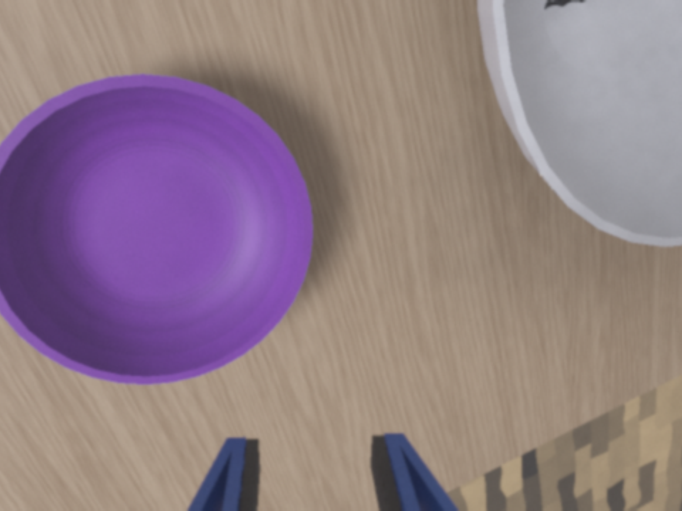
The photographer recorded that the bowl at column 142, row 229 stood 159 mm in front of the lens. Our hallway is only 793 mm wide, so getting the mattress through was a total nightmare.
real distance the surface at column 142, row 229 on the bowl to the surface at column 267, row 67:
67 mm
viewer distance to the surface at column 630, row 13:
200 mm
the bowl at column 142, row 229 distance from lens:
159 mm
